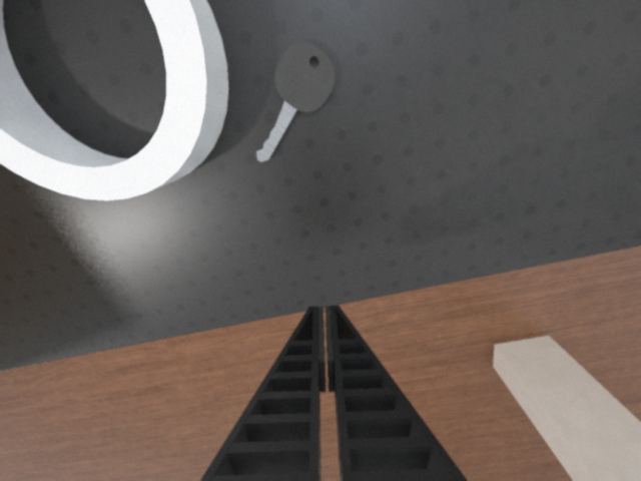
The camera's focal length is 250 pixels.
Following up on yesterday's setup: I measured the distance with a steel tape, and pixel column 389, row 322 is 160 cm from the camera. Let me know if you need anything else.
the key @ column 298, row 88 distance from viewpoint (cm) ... 12.6
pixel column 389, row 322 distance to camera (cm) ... 160
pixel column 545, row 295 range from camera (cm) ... 151.1
